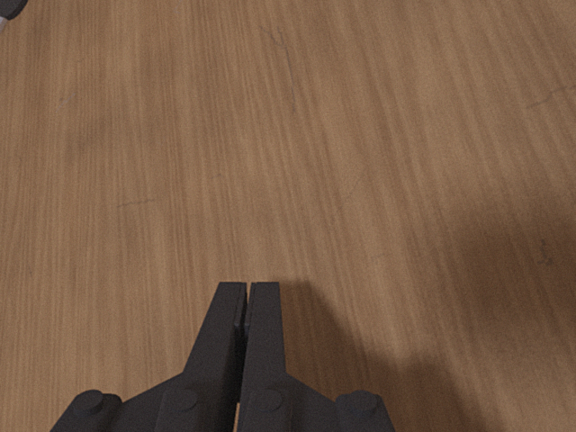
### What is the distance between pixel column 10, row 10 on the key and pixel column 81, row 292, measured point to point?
19.3 cm

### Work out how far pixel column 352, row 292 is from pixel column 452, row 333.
2.8 cm

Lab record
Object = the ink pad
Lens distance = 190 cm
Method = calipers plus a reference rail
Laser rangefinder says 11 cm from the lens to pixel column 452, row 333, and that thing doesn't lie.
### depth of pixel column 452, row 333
11 cm

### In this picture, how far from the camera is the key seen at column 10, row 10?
26.8 cm

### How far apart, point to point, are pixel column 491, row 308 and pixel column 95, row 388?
13.3 cm

